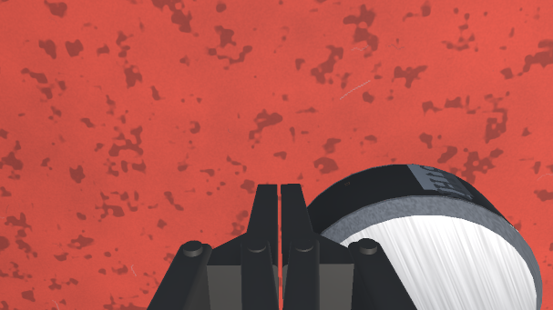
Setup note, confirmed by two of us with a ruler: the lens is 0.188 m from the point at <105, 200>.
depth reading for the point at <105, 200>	0.188 m.
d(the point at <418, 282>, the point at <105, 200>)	0.13 m.
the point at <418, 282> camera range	0.153 m.
